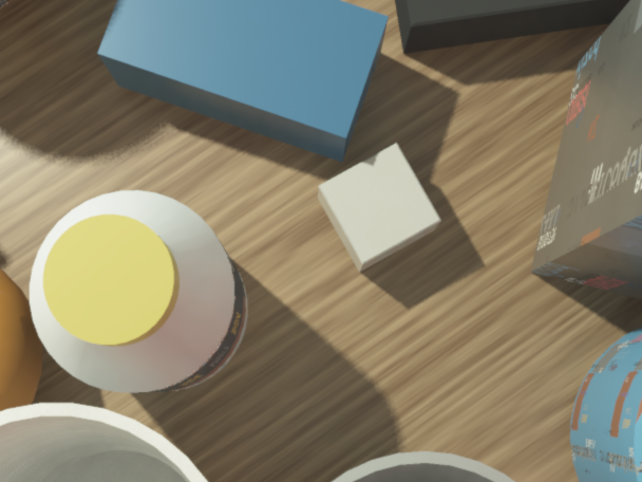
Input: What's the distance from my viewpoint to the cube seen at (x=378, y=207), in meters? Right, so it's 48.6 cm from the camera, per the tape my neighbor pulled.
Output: 0.486 metres
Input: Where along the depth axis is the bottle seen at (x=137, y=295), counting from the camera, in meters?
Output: approx. 0.365 metres
